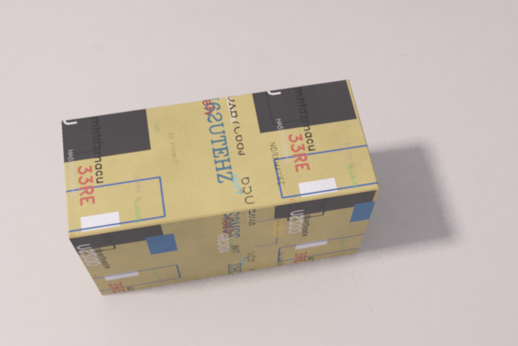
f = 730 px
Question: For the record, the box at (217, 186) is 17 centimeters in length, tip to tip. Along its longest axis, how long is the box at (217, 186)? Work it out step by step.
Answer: Real size ≈ 17.0 cm (given)
No estimate is needed, so the answer is 17.0 cm.
